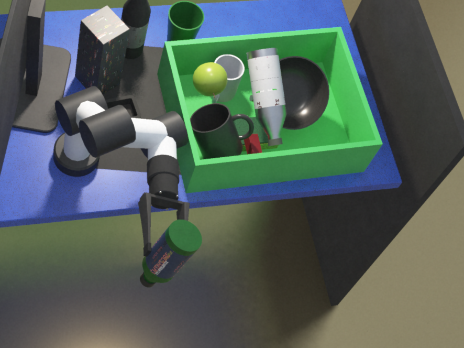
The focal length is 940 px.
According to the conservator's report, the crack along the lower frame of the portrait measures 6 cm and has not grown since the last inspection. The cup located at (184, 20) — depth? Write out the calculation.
Physical size ~ 8.0 cm
Opposite edges: (168, 20), (203, 20)
Size in pixels = 203 - 168 = 35 px
Distance from the camera = focal length * physical size / size in pixels = 940 * 8.0 / 35 = 214.9 cm
